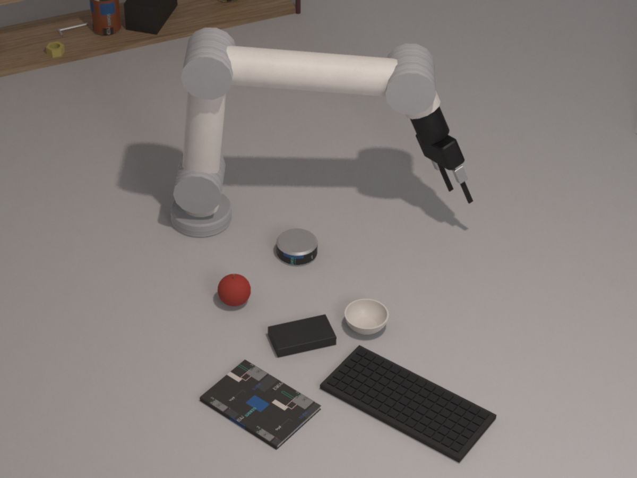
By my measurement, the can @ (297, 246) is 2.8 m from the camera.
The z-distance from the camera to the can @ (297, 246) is 2.8 m.
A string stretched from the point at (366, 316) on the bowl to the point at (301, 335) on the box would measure 0.15 m.
